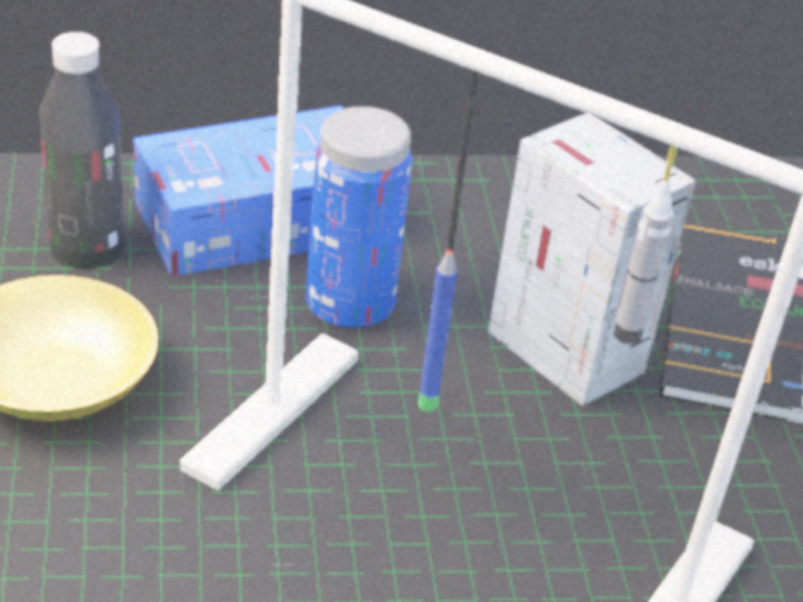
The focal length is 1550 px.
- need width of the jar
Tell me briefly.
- 2.5 inches, roughly.
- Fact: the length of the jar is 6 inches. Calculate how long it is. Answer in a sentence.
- You said it's 6 inches.
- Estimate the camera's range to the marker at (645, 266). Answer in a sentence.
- The depth is 30.7 inches.
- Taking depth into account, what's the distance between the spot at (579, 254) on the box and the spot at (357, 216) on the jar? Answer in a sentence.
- I get 5.8 inches.
